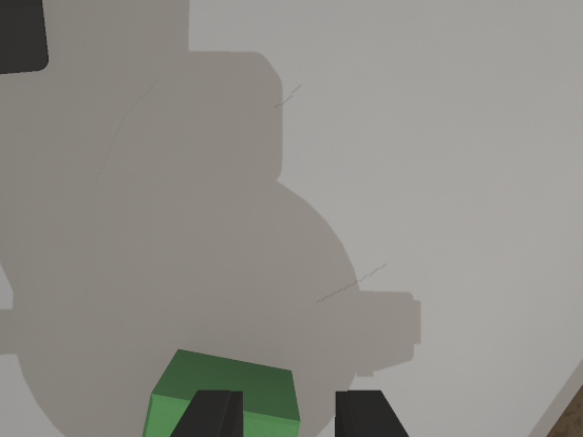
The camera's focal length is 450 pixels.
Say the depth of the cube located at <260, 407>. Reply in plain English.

Maybe 9.9 centimeters.

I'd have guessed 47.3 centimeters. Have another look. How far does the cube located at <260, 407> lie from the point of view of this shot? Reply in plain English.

Depth: 9.9 centimeters.

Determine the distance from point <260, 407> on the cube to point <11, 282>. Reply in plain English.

Roughly 7.8 centimeters.

